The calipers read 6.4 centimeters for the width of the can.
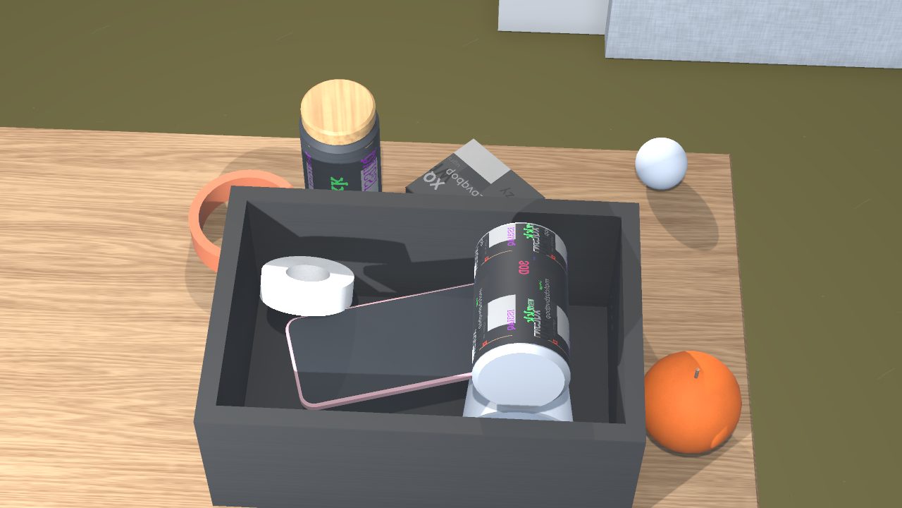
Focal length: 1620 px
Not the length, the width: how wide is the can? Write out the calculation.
Actual size = 6.4 cm (given)
There's nothing to calculate: the width is 6.4 cm.
